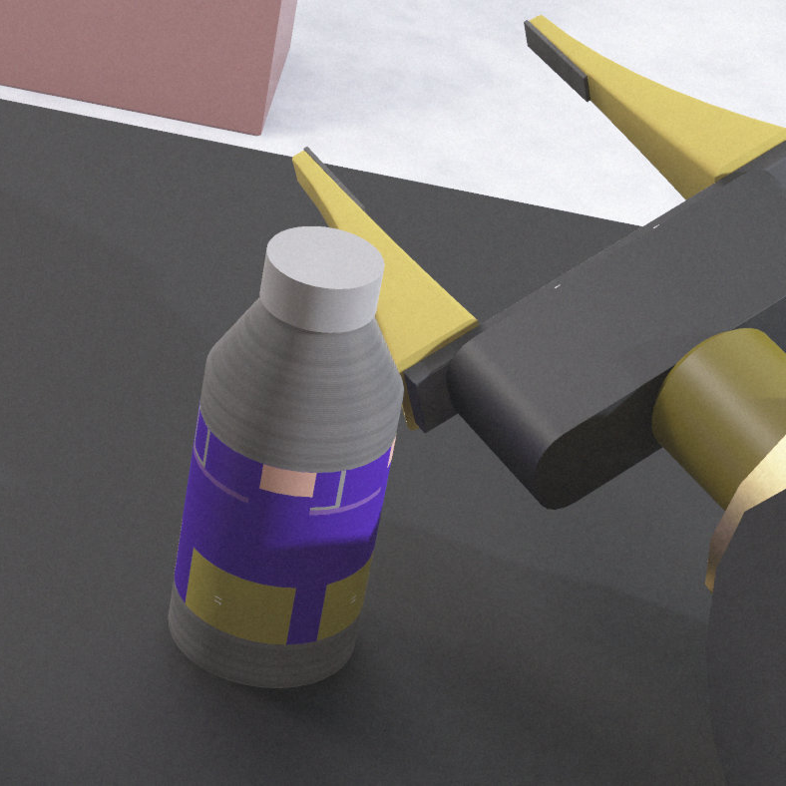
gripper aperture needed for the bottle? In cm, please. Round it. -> The width across the bottle works out to 5 centimeters.
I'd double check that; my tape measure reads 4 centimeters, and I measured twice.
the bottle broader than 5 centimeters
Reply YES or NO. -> NO
